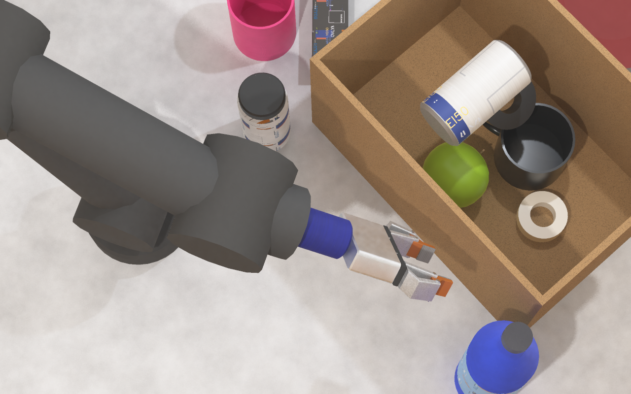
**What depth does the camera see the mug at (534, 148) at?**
approximately 5.7 ft

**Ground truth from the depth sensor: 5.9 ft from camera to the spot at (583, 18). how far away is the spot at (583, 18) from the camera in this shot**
5.9 ft

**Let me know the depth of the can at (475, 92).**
approximately 5.1 ft

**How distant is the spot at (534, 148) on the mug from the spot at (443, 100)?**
approximately 0.7 ft

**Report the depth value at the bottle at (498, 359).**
approximately 4.7 ft

